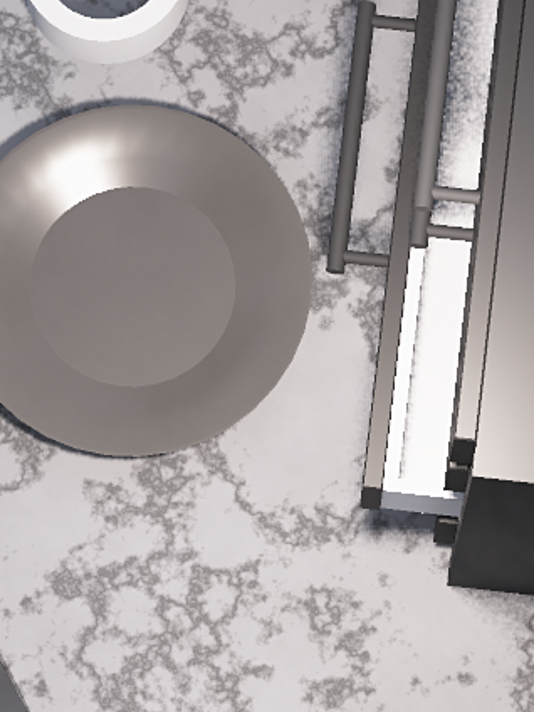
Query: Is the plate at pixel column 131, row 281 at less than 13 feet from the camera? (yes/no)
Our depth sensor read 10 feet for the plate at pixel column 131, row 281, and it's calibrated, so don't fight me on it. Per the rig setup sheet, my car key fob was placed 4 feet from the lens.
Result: yes
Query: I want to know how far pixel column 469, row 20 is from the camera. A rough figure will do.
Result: 10 feet
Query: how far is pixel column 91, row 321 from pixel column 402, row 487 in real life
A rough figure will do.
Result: 1 foot
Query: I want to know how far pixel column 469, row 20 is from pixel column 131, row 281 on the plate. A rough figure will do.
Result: 1 foot
